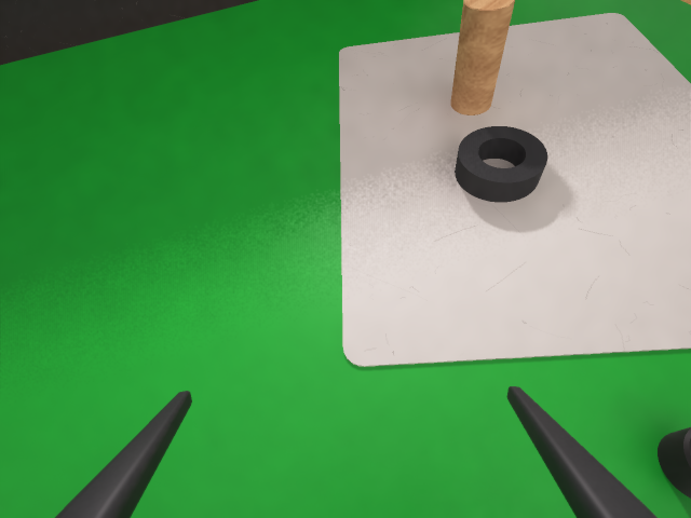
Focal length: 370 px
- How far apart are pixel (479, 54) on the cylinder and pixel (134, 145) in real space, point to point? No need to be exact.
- about 12 in
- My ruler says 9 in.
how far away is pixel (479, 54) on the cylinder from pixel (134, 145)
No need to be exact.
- 9 in
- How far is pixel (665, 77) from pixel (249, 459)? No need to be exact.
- about 12 in
